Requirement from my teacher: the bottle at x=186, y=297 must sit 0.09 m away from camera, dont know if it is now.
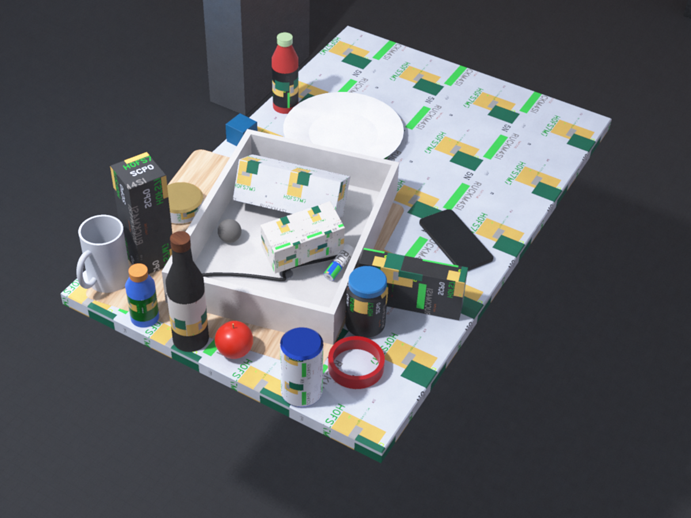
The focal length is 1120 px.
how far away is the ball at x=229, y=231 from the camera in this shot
Around 1.98 m
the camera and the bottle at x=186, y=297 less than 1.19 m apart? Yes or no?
No
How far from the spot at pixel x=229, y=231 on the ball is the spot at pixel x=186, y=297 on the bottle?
Around 0.27 m
